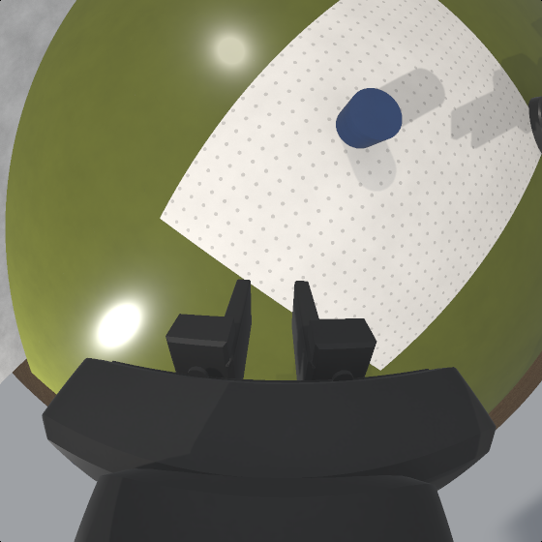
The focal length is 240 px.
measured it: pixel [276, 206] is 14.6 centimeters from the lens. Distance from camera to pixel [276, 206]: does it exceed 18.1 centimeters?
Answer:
no
